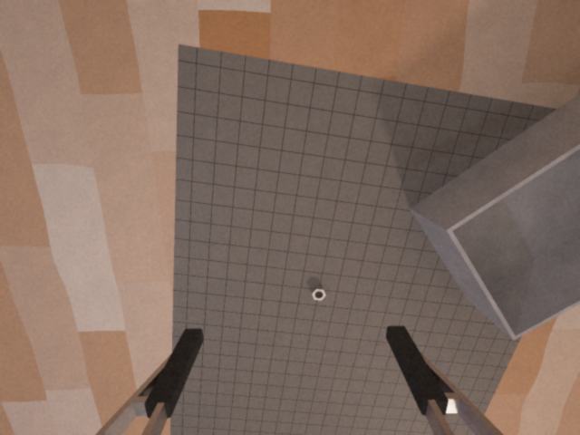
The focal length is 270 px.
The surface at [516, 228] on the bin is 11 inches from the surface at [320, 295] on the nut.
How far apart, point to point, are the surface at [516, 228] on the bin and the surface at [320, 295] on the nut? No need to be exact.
11 inches, going by the figure you gave.
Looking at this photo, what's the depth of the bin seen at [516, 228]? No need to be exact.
14 inches from the camera.
